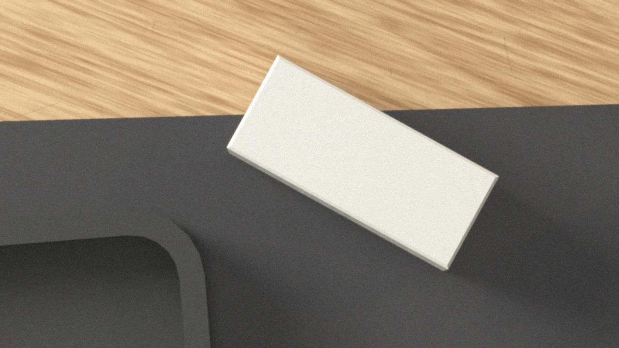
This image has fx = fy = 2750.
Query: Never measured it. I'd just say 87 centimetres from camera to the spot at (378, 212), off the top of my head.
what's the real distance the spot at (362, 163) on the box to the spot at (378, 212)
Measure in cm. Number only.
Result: 1.4
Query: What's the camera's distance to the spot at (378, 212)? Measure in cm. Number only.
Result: 75.2
